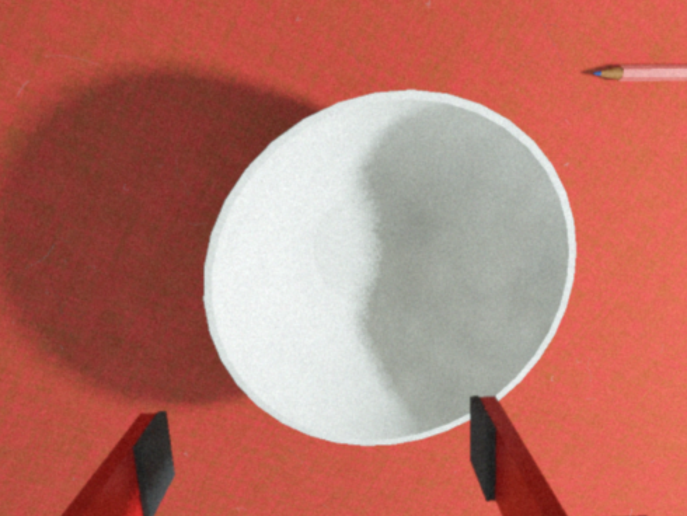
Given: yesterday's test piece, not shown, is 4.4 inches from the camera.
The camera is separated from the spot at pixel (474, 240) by 10 inches.
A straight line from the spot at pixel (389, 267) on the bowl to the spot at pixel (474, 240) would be 2 inches long.
